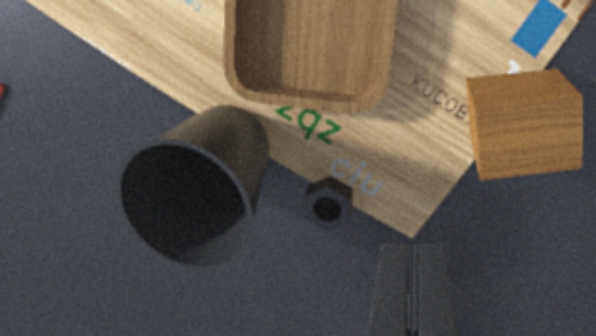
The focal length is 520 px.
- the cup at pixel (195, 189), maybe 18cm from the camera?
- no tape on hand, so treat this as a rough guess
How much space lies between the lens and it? ~36.7cm
